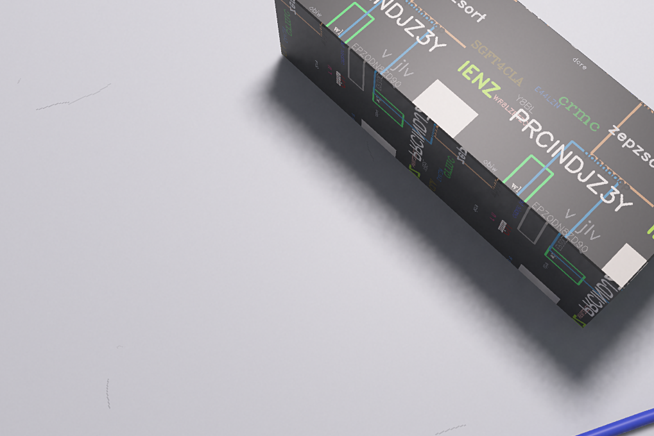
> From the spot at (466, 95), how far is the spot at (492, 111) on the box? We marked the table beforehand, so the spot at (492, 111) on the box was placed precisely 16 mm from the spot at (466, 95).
16 mm
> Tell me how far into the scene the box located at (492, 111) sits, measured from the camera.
473 mm
